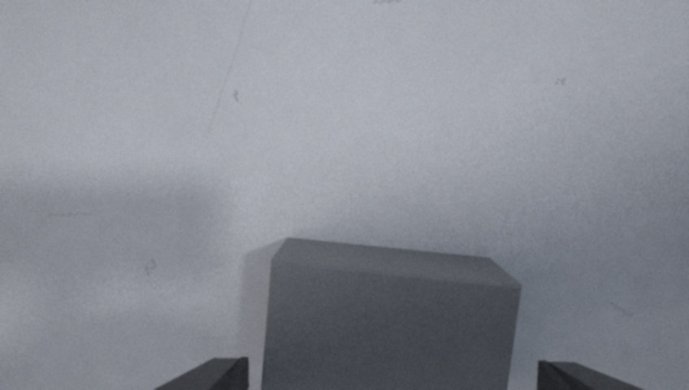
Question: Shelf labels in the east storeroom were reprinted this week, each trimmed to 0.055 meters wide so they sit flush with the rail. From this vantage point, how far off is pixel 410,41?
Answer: Maybe 0.129 meters.

